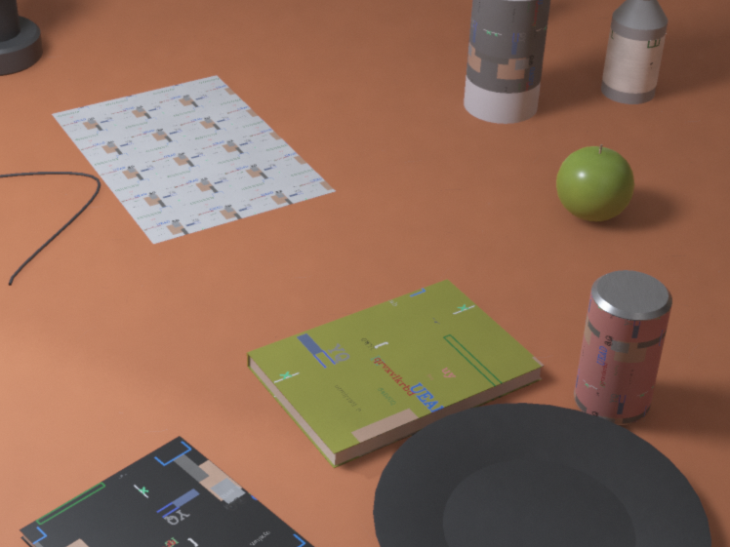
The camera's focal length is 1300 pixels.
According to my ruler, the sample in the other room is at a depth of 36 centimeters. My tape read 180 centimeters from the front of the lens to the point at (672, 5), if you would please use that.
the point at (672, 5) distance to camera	180 centimeters
